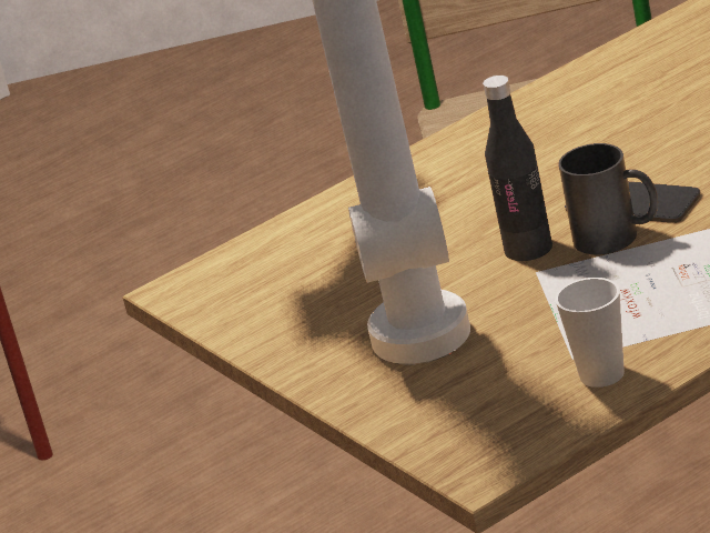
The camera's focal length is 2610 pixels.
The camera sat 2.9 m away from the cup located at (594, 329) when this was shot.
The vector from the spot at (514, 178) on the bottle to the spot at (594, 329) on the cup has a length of 0.33 m.
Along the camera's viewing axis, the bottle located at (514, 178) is 3.17 m out.
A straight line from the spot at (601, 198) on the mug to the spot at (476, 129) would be 0.43 m long.
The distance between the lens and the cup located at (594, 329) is 2.9 m.
